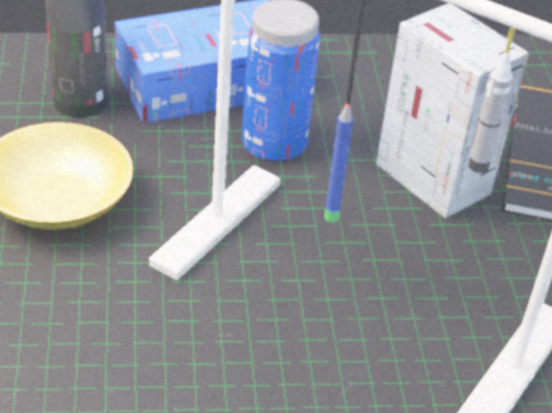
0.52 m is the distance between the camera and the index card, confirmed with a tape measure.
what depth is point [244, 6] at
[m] About 1.202 m.
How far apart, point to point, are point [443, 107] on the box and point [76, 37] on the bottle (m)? About 0.348 m.
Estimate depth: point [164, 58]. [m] About 1.121 m.
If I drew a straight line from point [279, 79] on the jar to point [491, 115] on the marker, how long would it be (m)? About 0.29 m.
